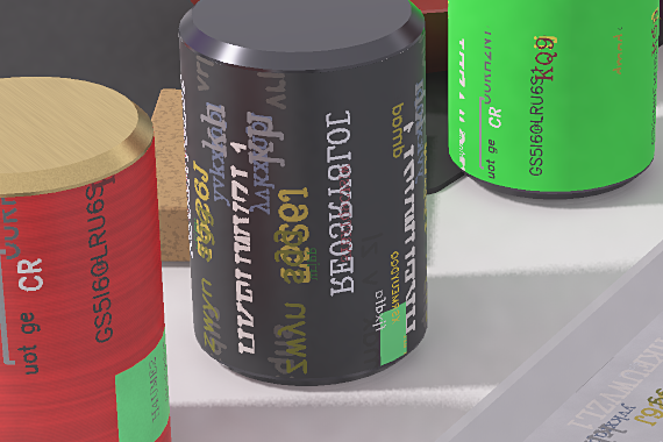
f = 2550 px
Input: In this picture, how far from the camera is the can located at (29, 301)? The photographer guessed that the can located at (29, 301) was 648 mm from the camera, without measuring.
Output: 673 mm
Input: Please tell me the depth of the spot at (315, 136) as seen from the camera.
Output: 740 mm
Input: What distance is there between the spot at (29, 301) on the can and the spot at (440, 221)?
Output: 241 mm
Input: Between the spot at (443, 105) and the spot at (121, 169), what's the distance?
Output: 314 mm
